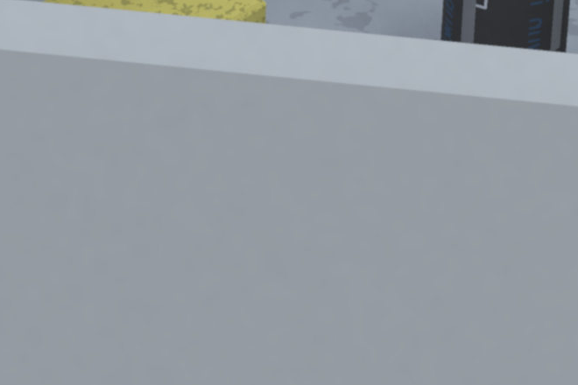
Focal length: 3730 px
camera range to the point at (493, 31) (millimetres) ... 1486
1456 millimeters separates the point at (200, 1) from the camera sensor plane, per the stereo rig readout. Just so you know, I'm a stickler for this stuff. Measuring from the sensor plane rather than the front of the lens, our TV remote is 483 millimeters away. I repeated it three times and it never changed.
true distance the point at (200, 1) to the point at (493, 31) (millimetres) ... 123
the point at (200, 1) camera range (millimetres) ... 1456
